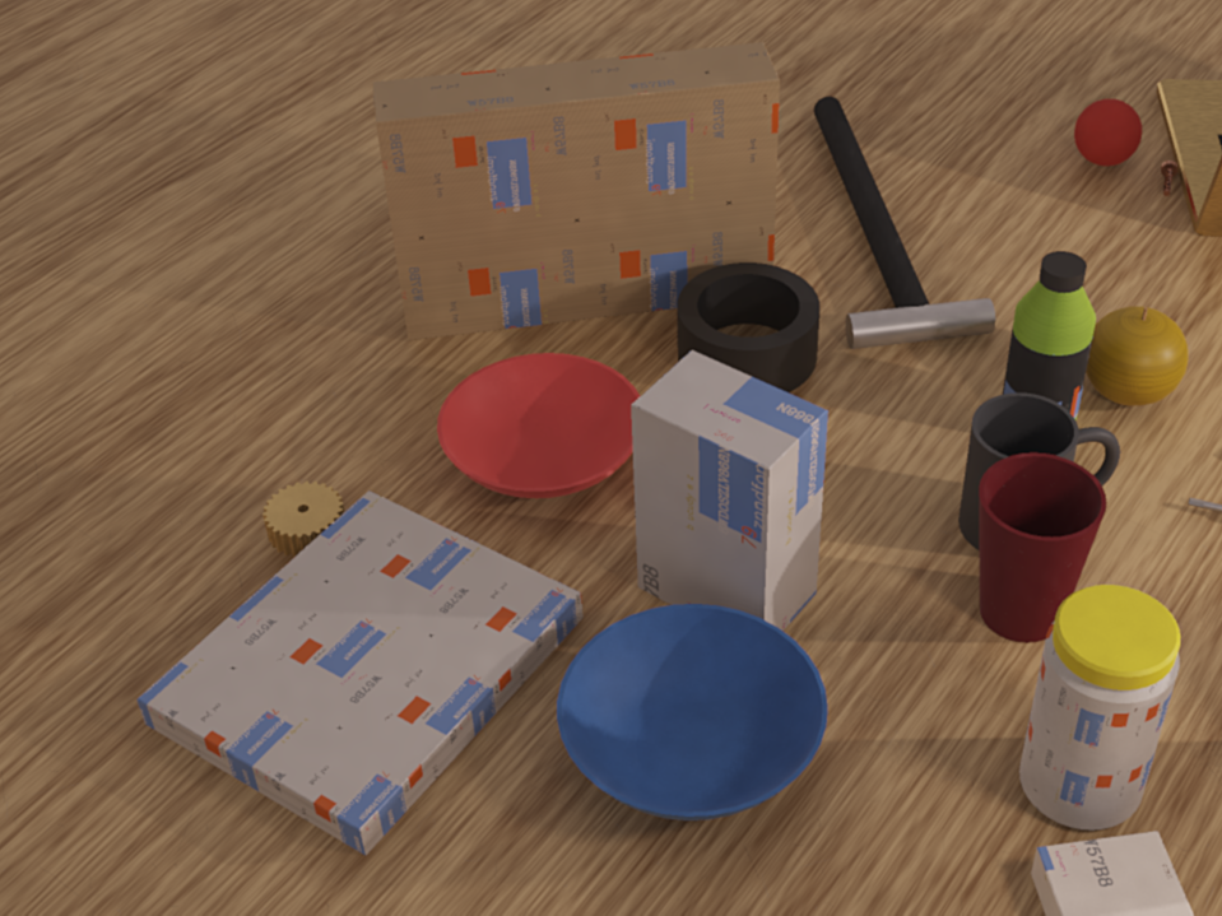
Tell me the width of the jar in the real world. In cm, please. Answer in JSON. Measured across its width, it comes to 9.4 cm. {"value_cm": 9.4}
